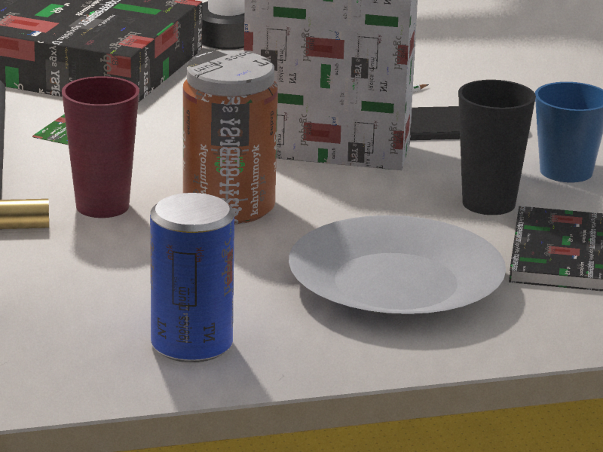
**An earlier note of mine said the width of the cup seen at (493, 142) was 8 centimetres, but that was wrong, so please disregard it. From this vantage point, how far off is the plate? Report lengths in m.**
1.79m from the camera.

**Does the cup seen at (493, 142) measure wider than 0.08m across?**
no

